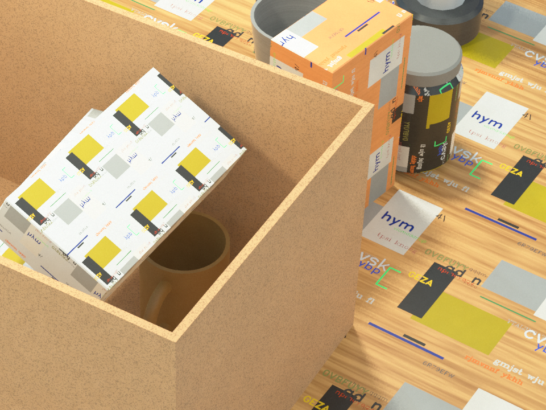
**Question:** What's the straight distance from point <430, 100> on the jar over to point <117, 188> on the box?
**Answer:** about 351 mm

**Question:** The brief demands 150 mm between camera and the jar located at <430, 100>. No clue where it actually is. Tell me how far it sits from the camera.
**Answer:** about 1440 mm

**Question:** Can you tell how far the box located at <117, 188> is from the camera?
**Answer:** about 1186 mm

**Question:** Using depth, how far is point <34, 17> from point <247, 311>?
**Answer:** about 328 mm

